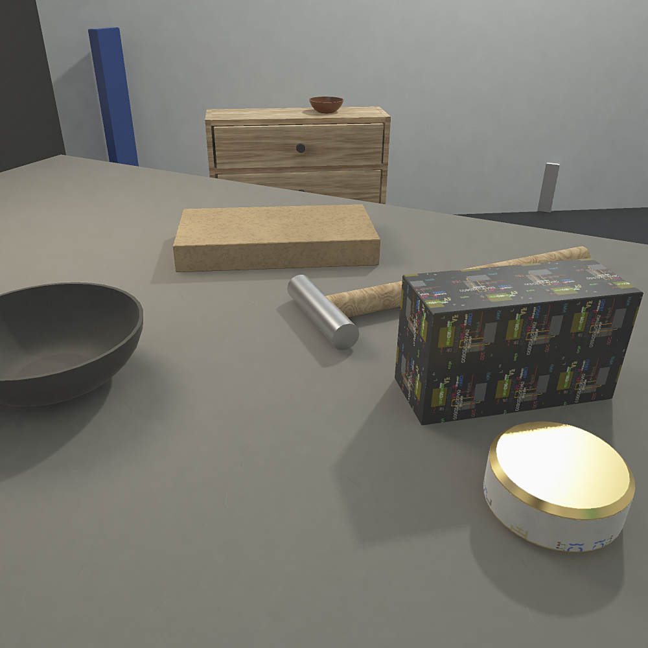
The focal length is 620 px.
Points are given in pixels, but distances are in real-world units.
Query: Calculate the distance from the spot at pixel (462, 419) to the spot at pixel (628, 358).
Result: 186 millimetres.
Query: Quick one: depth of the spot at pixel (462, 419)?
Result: 466 millimetres.
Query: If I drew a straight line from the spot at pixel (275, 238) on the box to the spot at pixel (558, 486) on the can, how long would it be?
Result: 435 millimetres.
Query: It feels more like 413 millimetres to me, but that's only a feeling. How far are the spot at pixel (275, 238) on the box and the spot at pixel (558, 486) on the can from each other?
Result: 435 millimetres.
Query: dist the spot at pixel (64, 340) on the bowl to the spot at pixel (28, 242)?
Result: 285 millimetres.
